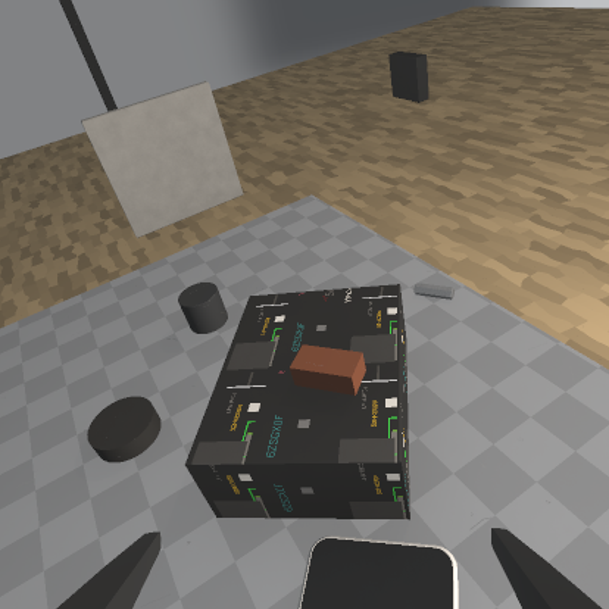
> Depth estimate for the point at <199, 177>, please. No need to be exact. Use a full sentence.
Along the camera's viewing axis, the point at <199, 177> is 236 centimetres out.
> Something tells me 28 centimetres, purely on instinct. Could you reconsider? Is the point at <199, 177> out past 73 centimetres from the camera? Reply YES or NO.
YES.
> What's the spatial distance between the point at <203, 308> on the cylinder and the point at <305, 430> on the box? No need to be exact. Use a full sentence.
The vector from the point at <203, 308> on the cylinder to the point at <305, 430> on the box has a length of 18 centimetres.
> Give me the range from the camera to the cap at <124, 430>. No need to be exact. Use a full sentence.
The range from the camera to the cap at <124, 430> is 33 centimetres.
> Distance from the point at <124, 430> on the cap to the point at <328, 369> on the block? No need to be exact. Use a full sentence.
Between the point at <328, 369> on the block and the point at <124, 430> on the cap, the distance is 15 centimetres.
